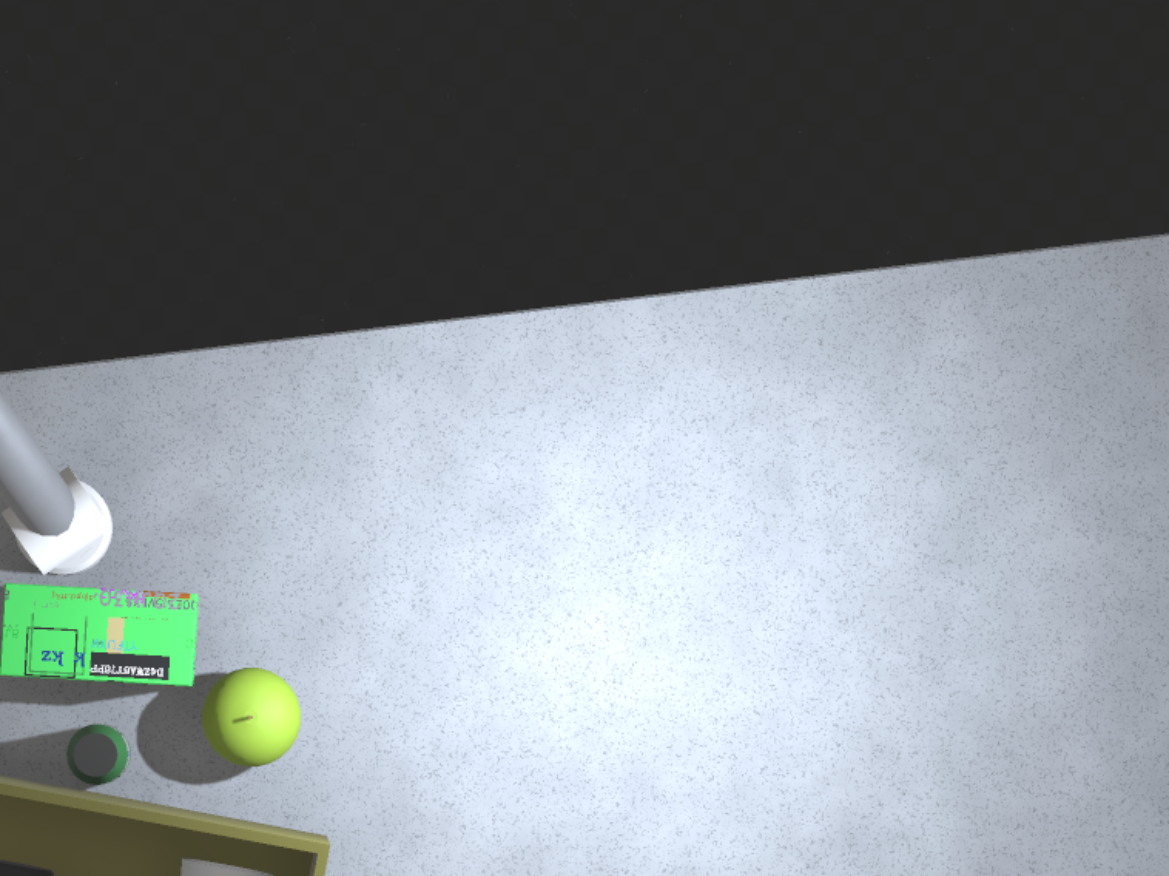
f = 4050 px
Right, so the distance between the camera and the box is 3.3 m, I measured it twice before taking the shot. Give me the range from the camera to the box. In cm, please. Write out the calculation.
Depth ≈ 330.0 cm (given)
Answer: 330.0 cm
